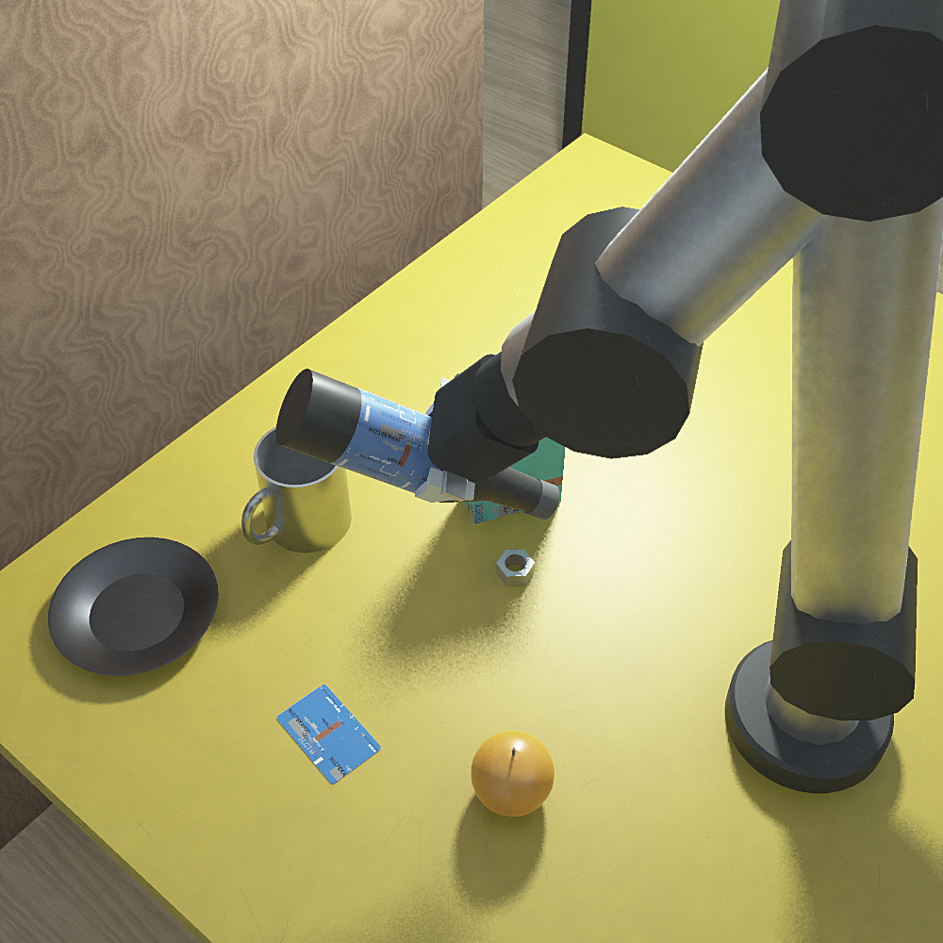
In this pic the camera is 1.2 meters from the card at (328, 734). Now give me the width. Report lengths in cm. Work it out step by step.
Distance ~ 120.0 cm (your figure)
Opposite edges: (305, 752), (351, 714)
Apparent size = sqrt((351 - 305)**2 + (752 - 714)**2) = 60 px
Focal length ~ 1220 px
Actual size = distance * apparent size / focal length = 120.0 * 60 / 1220 = 5.9 cm
